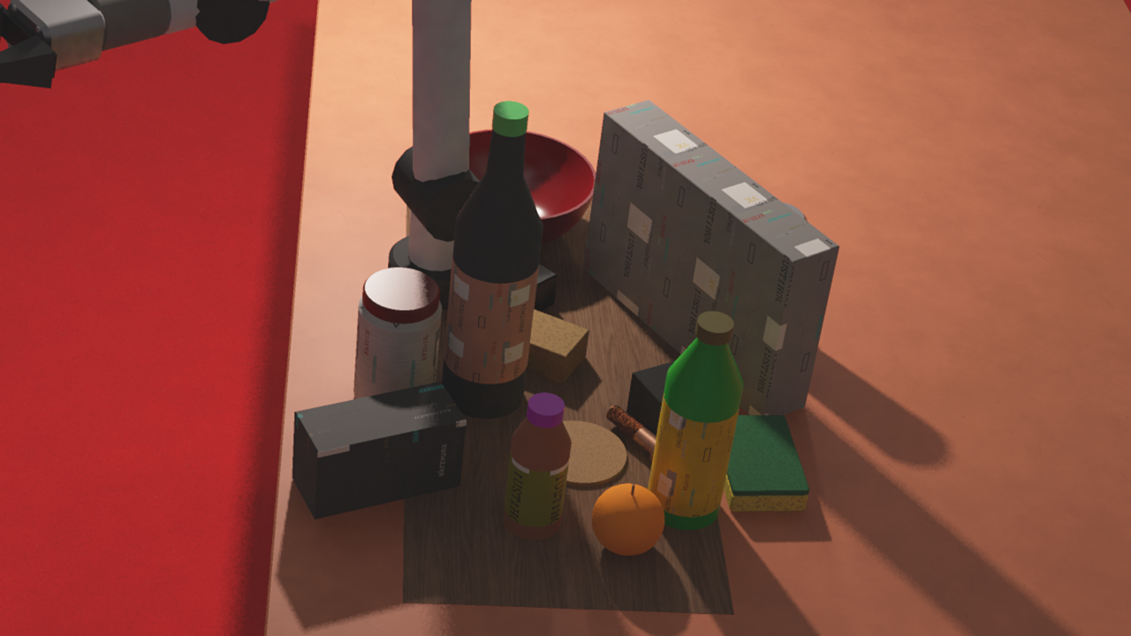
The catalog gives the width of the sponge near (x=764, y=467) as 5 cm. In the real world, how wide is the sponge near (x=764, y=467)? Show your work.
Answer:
Physical span ~ 5.0 cm (your figure)
No estimate is needed, so the answer is 5.0 cm.
